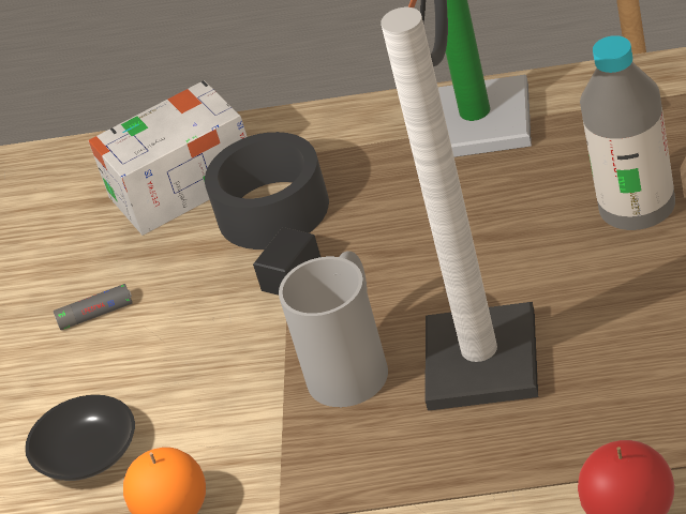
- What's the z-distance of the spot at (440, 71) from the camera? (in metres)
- 3.3 meters
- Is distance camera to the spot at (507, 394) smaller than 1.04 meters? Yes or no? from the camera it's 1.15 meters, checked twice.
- No
